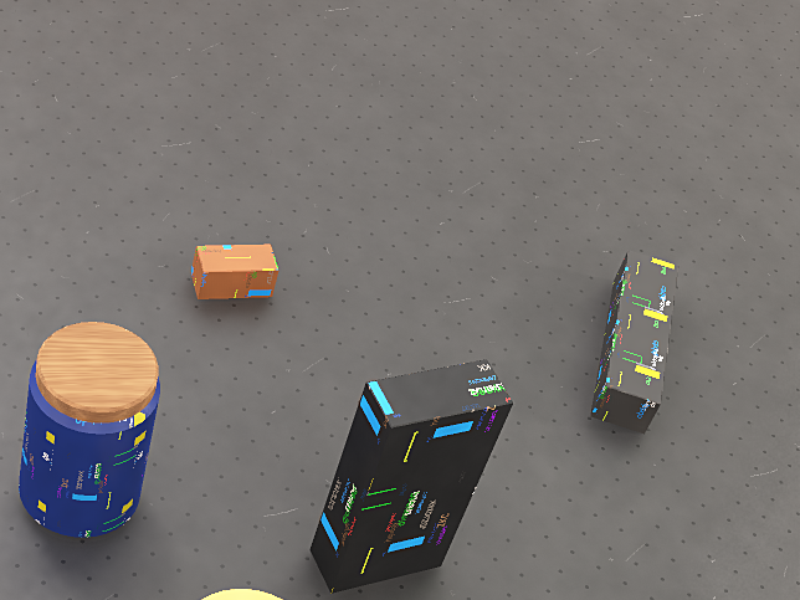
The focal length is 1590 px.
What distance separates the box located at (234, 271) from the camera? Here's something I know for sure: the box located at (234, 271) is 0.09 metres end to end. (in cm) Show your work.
Actual span ≈ 9.0 cm, as given
Edges: (191, 272), (277, 272)
Apparent span = 277 − 191 = 86 px
Distance = focal length × actual span / apparent span = 1590 × 9.0 / 86 = 166.4 cm
